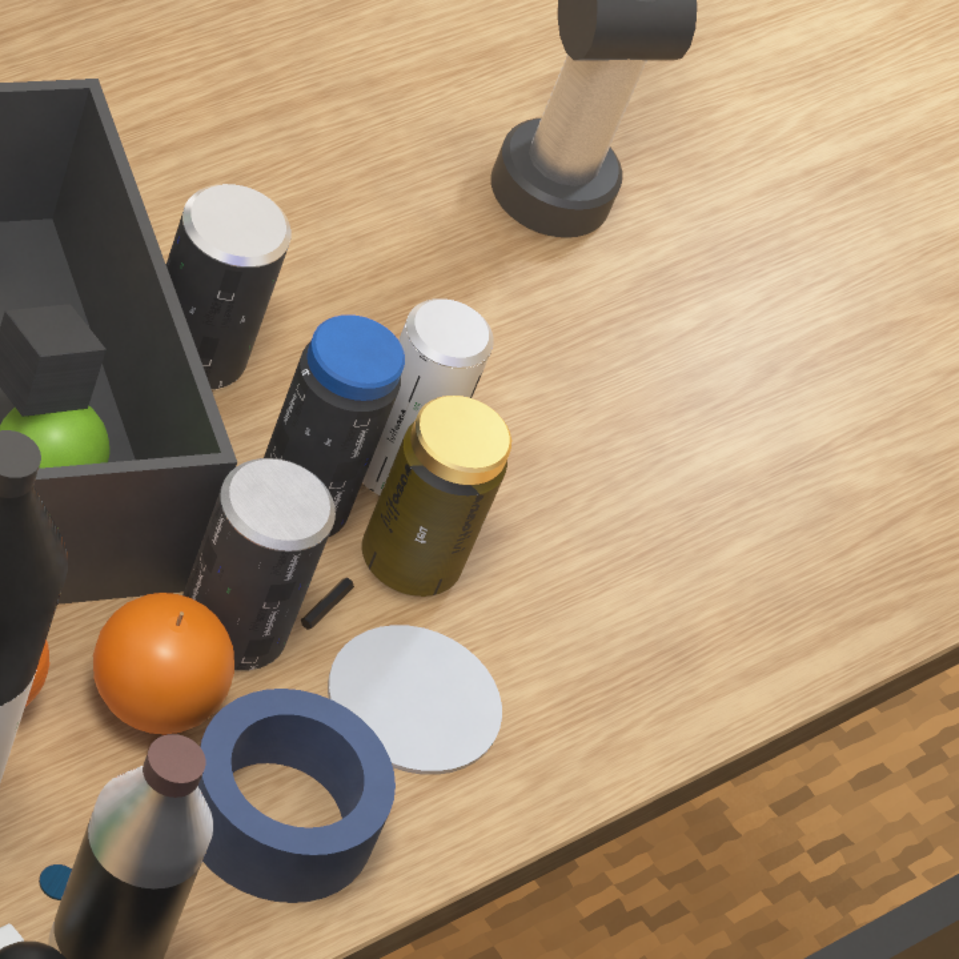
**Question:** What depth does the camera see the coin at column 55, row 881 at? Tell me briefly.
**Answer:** Roughly 2.13m.

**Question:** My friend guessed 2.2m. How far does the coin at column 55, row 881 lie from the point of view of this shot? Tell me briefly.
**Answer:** Approximately 2.13m.

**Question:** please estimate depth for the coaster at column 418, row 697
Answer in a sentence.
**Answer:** It's about 2.28m away.

